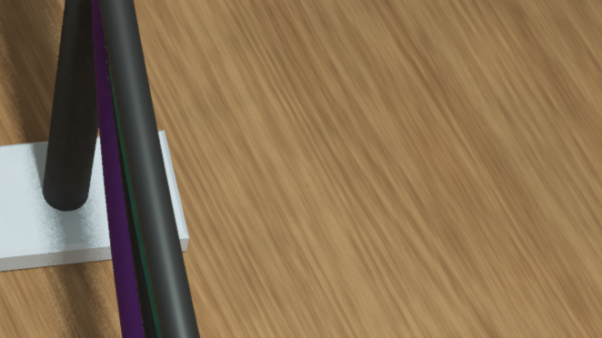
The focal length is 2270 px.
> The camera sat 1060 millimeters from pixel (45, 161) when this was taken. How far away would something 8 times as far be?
8480 millimeters
